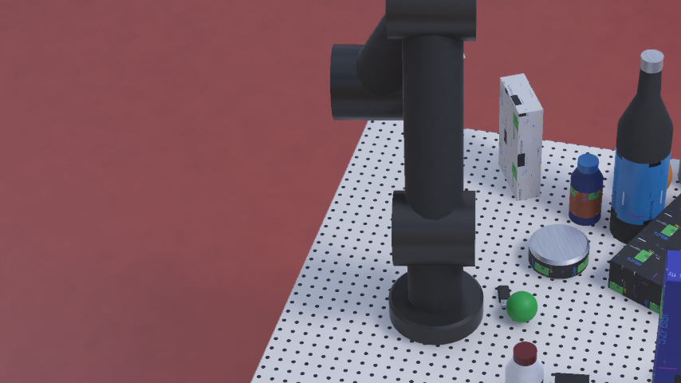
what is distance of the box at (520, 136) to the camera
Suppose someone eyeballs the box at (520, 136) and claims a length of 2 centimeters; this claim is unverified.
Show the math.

Physical size ≈ 18.3 cm
Edge pixels: (519, 199), (521, 73)
Apparent size = √((521 − 519)² + (199 − 73)²) = 126 px
Focal length ≈ 1590 px
Depth = focal length × physical size ÷ apparent size = 1590 × 18.3 ÷ 126 = 230.9 cm
